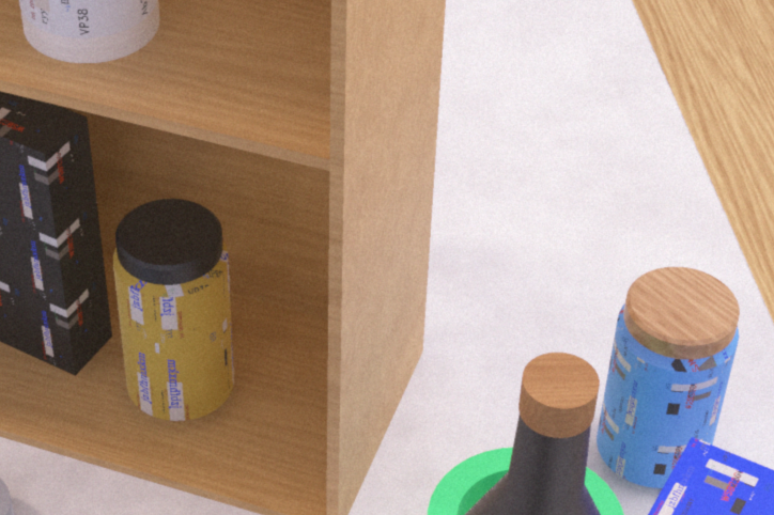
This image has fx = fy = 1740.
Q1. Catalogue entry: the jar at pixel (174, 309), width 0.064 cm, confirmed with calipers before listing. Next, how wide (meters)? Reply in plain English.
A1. It looks closer to 0.064 m, so I'd double-check that 0.064 cm.

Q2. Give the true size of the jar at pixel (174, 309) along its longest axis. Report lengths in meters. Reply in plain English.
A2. 0.137 m.

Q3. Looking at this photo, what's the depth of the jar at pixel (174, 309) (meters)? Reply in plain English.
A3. Its depth is about 0.976 m.

